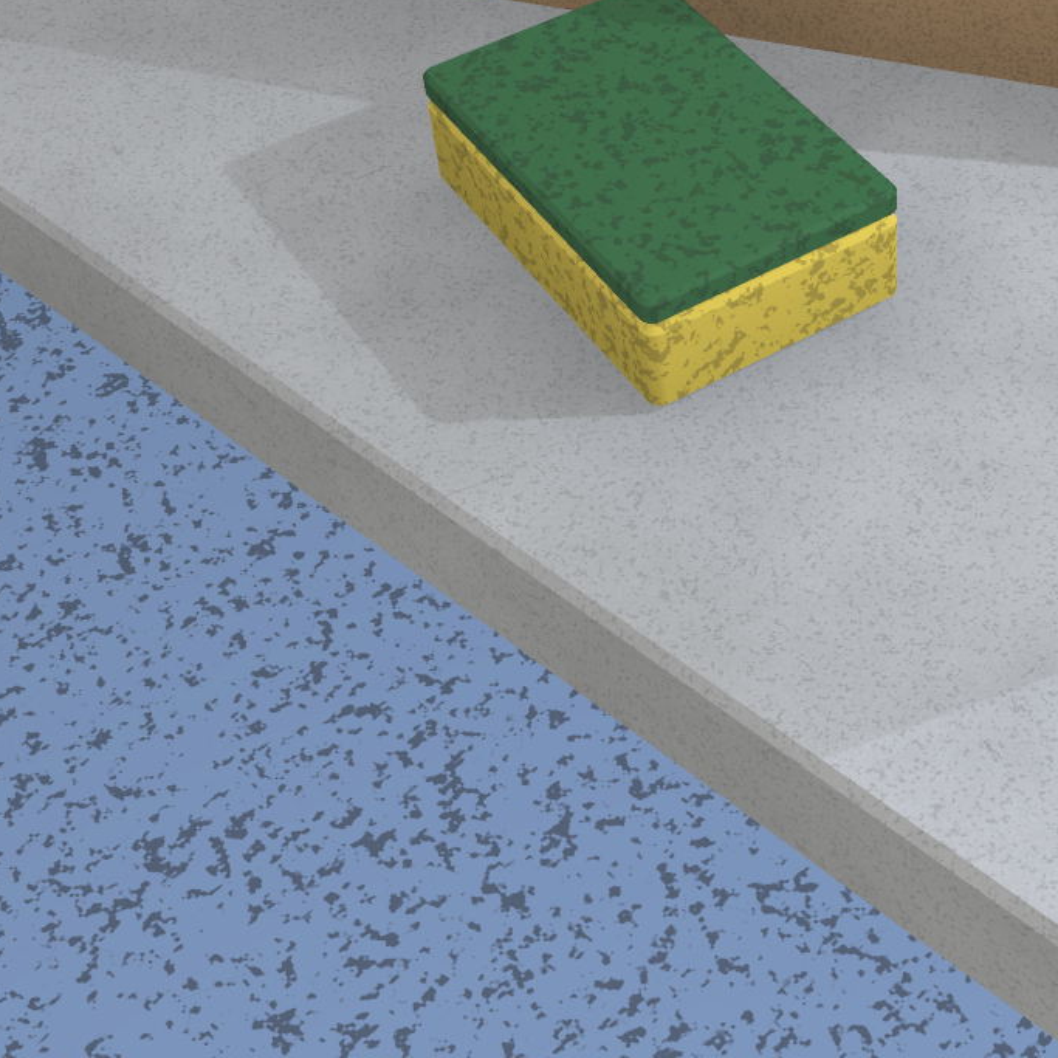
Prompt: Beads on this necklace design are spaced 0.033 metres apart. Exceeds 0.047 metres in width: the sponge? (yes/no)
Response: Yes.

